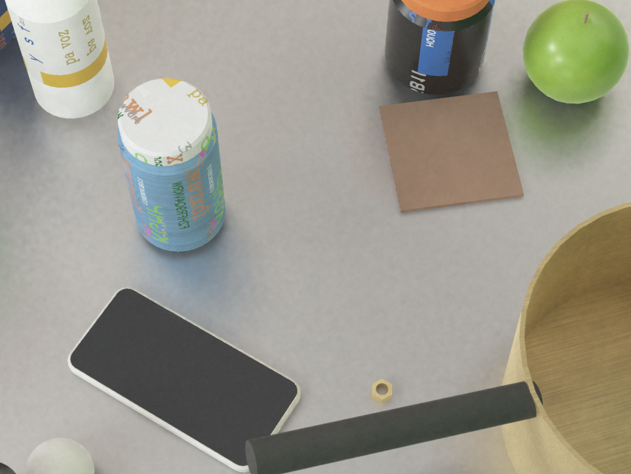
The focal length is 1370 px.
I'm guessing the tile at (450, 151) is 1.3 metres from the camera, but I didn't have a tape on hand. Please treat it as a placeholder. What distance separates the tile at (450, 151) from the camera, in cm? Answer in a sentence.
Its depth is about 98.9 centimeters.
